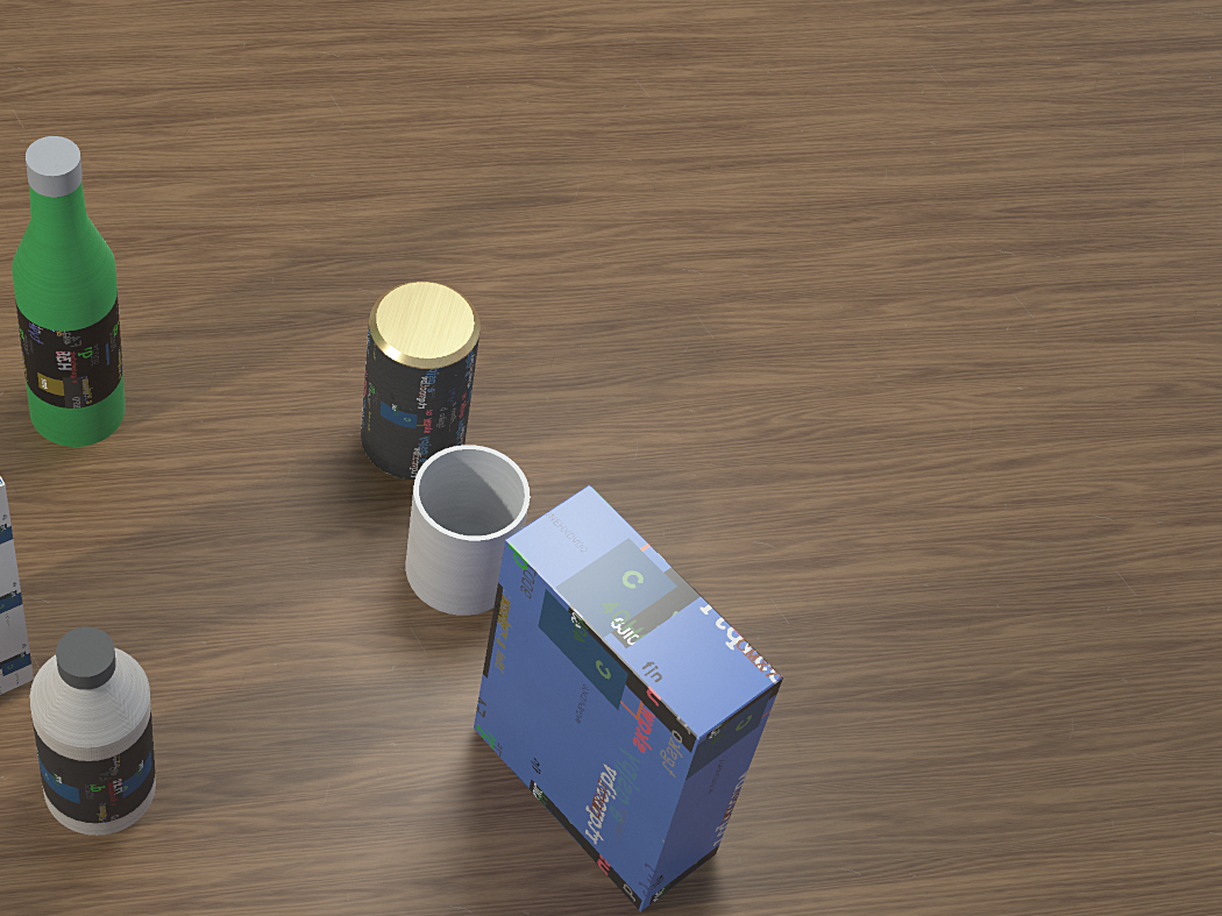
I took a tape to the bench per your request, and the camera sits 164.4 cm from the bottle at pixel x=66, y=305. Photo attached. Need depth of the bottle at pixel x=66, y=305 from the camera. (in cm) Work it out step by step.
Distance ≈ 164.4 cm (from the question)
There's nothing to calculate: the depth is 164.4 cm.
